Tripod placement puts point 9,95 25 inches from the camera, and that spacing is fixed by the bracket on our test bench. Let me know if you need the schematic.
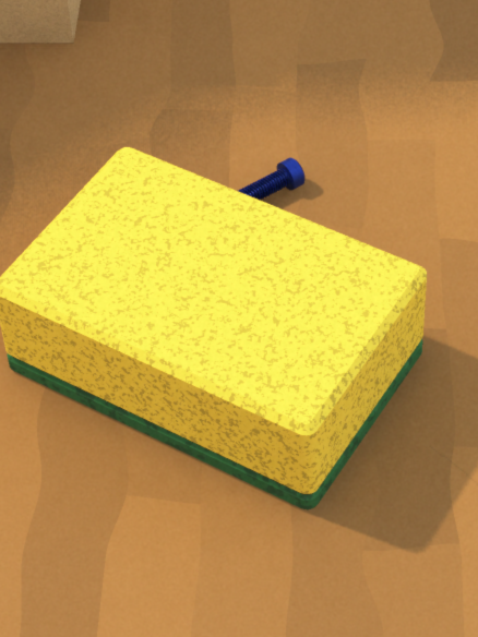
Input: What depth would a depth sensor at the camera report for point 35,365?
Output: ~21.2 inches
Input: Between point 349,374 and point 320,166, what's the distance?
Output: ~5.2 inches
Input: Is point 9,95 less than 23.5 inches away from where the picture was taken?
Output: no
